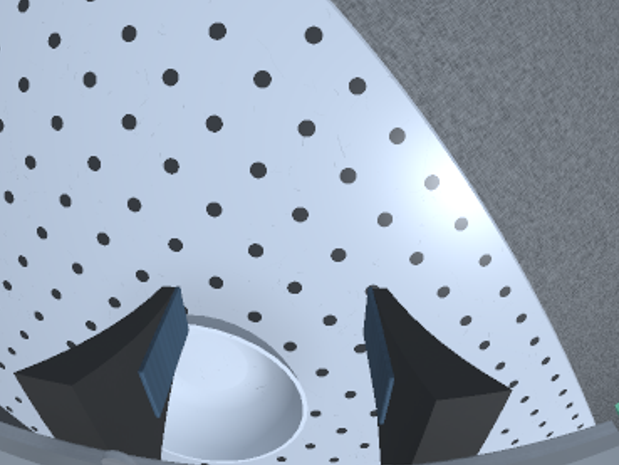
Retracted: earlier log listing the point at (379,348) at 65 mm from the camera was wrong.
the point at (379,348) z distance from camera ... 74 mm
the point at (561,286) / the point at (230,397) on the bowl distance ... 1411 mm
